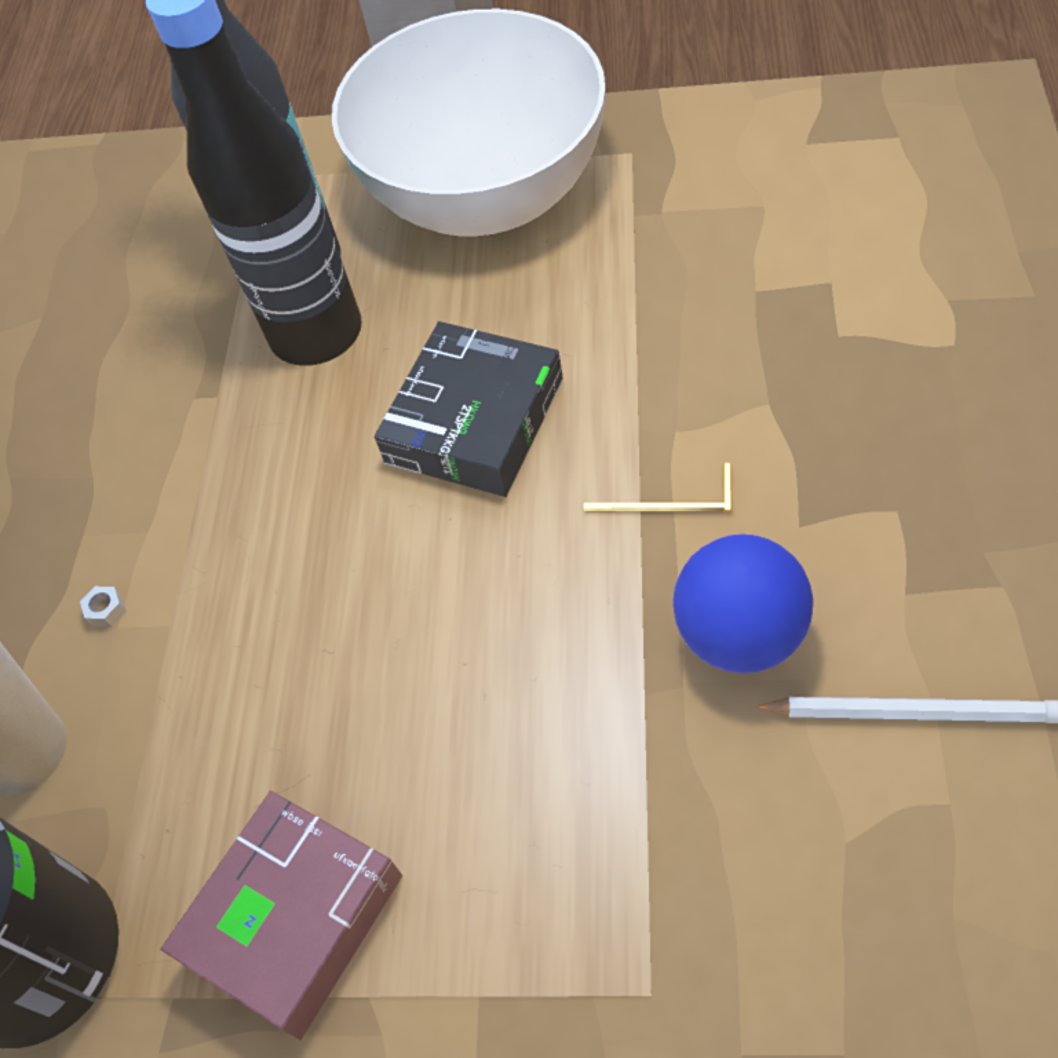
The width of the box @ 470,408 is 81 millimetres.
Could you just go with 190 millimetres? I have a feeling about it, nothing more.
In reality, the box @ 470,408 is 81 millimetres wide.
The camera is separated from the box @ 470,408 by 673 millimetres.
